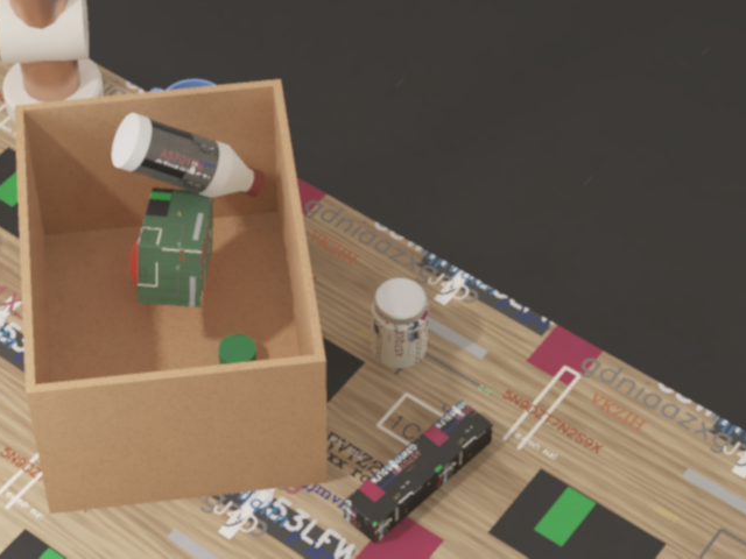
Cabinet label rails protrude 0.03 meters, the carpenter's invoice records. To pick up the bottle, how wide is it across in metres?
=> 0.06 meters.
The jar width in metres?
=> 0.06 meters.
